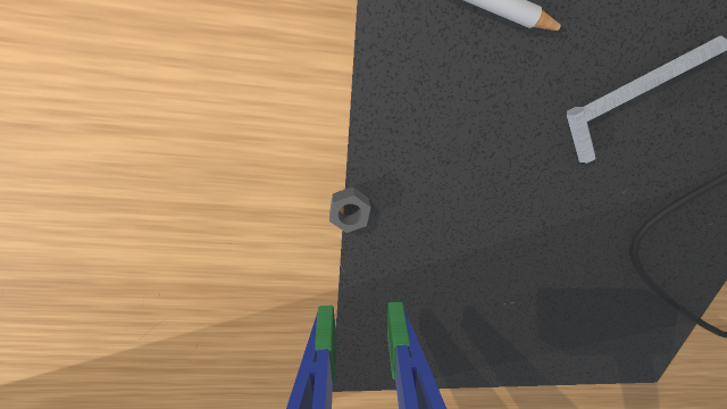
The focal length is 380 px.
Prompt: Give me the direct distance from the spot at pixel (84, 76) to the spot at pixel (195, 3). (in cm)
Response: 5.8 cm

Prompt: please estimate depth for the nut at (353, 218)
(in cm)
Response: 20 cm

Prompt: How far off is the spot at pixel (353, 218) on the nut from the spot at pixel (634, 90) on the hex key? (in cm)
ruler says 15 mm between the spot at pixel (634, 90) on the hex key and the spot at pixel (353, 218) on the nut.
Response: Roughly 14.7 cm. The 15 mm figure must have the wrong number or unit.

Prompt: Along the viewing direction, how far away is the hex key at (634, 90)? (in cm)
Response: 17.8 cm

